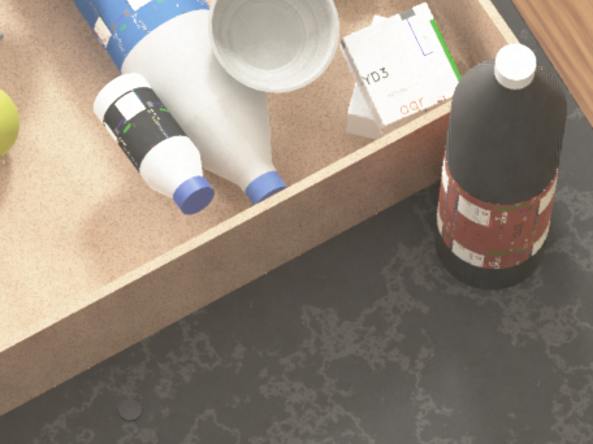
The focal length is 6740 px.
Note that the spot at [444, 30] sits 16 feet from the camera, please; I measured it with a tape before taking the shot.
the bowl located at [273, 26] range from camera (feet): 16
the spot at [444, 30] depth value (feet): 16
